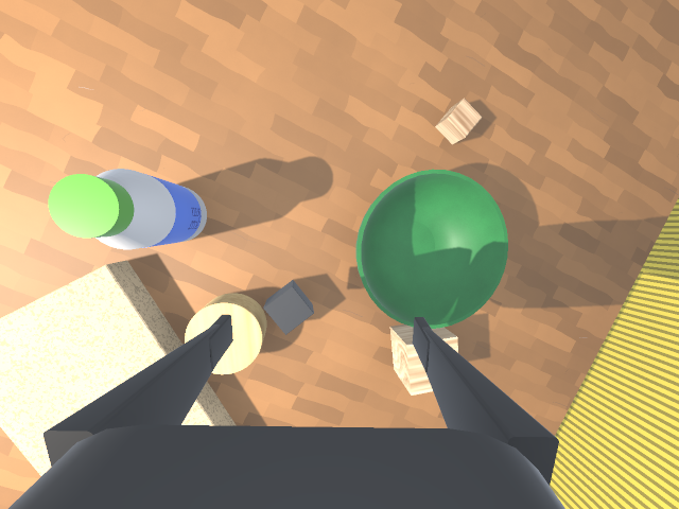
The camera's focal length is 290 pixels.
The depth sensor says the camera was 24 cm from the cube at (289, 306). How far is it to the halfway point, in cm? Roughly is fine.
12
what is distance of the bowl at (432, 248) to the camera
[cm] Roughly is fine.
28
